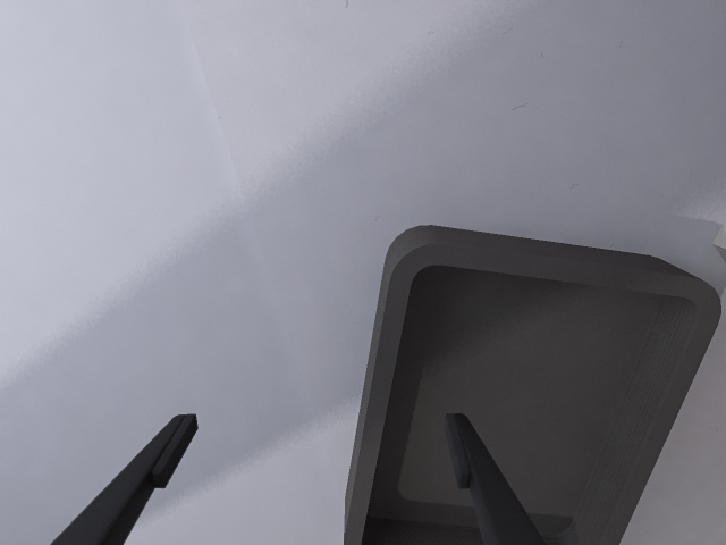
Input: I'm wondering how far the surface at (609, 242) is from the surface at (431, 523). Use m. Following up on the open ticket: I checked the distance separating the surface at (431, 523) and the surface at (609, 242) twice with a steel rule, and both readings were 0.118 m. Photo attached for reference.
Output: 0.118 m.
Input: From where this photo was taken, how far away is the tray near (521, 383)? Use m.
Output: 0.151 m.
